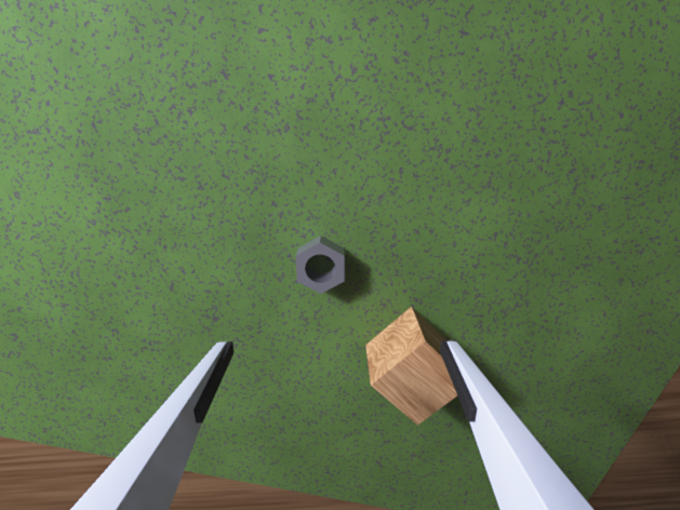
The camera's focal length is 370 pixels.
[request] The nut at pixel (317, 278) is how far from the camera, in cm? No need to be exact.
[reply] 21cm
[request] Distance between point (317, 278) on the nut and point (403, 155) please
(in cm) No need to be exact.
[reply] 8cm
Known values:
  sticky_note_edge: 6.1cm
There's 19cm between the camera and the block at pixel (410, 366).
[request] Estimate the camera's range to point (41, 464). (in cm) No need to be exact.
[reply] 26cm
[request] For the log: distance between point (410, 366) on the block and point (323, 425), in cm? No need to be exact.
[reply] 10cm
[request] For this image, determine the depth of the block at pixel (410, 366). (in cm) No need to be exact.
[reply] 19cm
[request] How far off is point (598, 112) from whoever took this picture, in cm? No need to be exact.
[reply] 19cm
